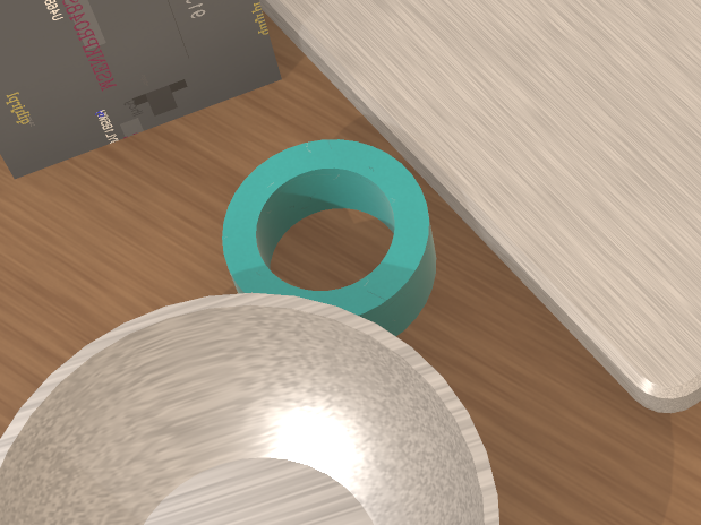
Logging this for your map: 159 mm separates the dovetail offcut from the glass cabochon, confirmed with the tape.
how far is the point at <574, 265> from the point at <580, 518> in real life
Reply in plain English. That's roughly 57 mm.
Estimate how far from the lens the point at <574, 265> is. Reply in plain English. The point at <574, 265> sits about 414 mm away.
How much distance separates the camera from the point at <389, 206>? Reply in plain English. It's 424 mm away.
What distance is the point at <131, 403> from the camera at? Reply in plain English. 405 mm or so.
